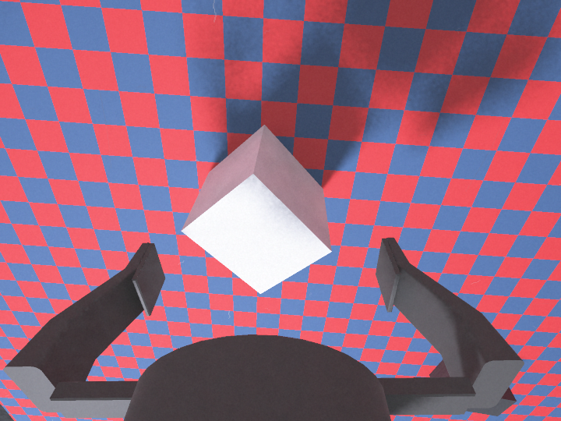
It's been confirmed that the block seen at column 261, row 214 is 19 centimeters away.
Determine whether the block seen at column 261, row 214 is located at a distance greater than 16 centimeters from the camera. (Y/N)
Y
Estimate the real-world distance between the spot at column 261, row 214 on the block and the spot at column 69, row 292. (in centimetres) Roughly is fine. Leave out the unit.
28
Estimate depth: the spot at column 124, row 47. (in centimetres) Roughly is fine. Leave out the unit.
21
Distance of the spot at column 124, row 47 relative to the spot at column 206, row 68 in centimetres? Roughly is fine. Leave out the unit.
5
